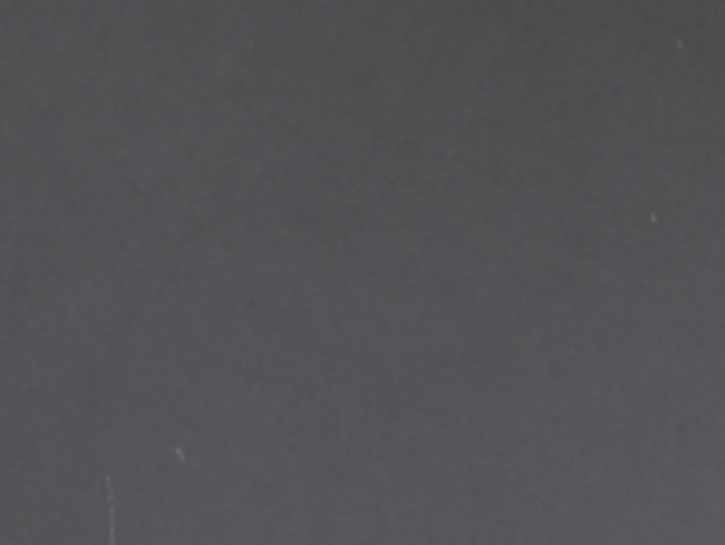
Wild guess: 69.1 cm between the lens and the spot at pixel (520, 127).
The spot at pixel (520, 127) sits 36 cm from the camera.
